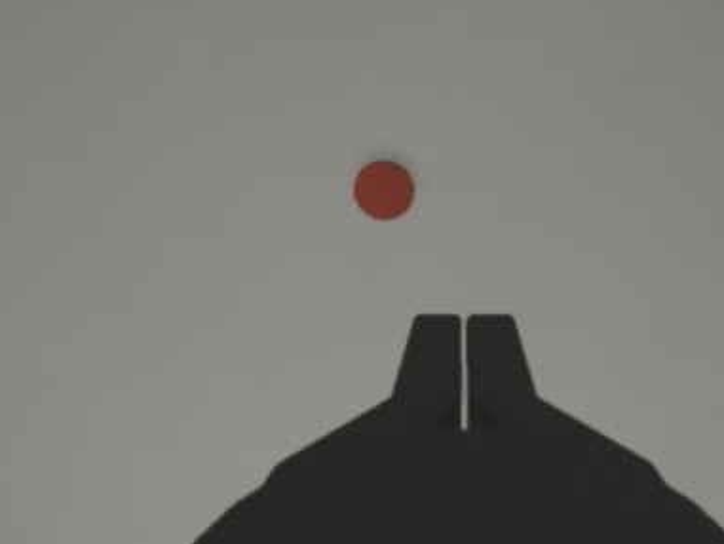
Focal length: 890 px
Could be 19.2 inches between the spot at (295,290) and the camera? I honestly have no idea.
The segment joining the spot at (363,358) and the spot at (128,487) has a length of 4.6 inches.
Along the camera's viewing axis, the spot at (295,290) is 13.2 inches out.
